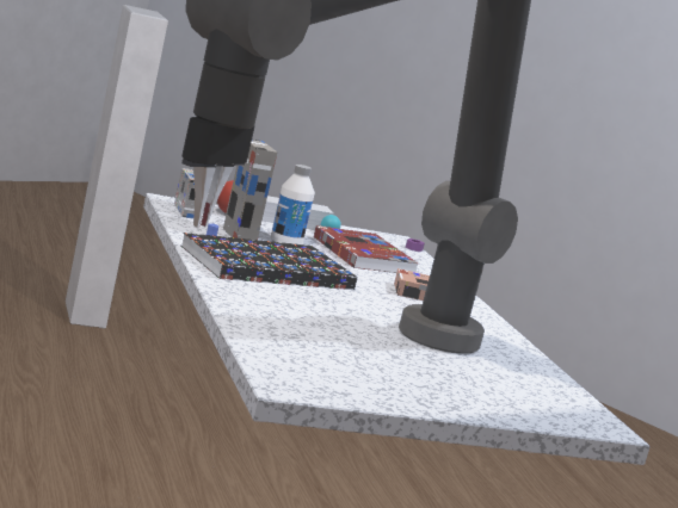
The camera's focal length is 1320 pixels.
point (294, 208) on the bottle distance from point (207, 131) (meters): 0.88
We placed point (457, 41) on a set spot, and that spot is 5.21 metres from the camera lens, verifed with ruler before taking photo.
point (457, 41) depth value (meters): 5.21
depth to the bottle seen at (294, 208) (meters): 2.37
